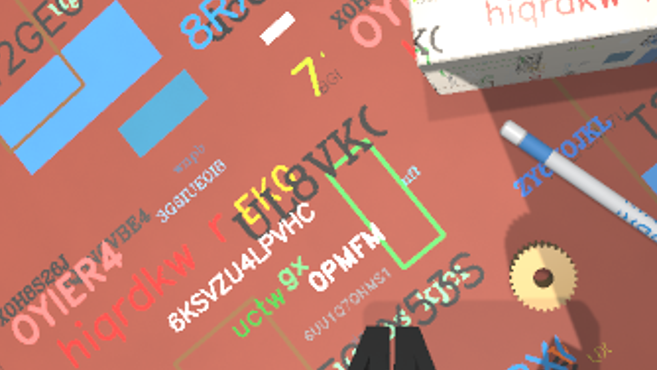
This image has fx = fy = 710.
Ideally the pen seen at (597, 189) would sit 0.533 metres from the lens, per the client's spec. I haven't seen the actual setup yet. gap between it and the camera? 0.275 metres
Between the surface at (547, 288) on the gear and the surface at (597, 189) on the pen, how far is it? 0.045 metres
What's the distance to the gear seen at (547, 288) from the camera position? 0.267 metres
